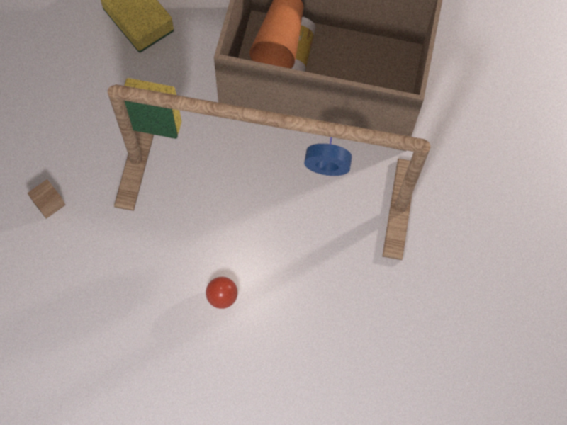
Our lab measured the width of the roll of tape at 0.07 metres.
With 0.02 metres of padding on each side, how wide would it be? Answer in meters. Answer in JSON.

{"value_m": 0.11}

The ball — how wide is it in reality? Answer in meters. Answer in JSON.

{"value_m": 0.05}

